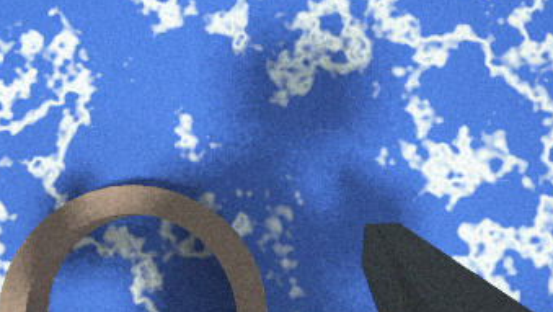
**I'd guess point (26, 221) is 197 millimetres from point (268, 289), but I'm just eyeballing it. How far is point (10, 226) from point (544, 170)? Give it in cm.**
Straight line: 21 centimetres.

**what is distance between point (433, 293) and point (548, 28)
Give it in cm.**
Just about 18.7 centimetres.

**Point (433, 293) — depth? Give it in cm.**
Close to 9.7 centimetres.

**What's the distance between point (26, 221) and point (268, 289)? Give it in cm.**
Roughly 10 centimetres in a straight line.

